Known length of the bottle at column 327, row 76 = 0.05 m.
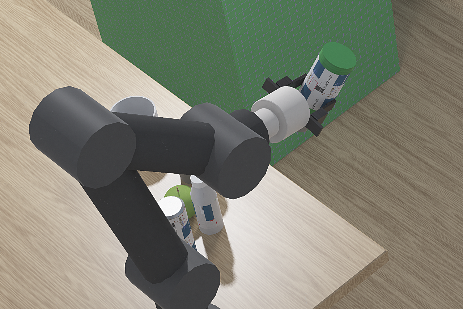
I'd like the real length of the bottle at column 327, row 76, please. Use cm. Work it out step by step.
True span ≈ 5.0 cm (from the question)
No estimate is needed, so the answer is 5.0 cm.
